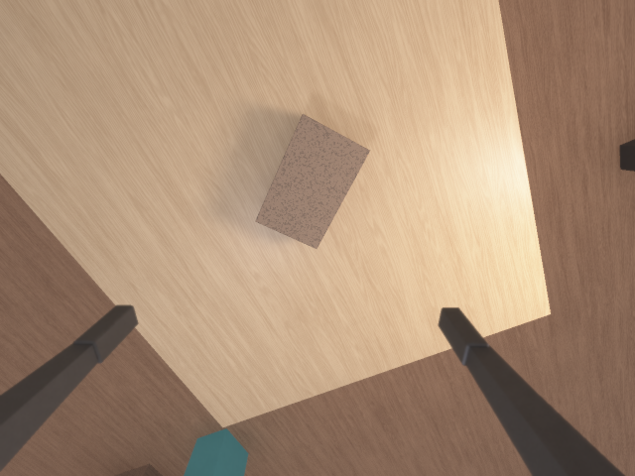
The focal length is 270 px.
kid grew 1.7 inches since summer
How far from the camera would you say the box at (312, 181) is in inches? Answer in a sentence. I'd say 14.5 inches.
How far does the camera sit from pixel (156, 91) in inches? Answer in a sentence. I'd estimate 14.3 inches.
